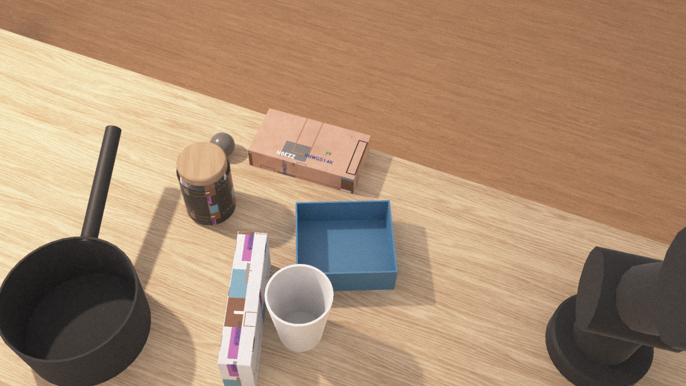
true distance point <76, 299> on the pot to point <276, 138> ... 37cm.
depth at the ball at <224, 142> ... 105cm.
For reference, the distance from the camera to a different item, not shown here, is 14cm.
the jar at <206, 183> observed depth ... 92cm.
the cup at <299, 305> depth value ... 91cm.
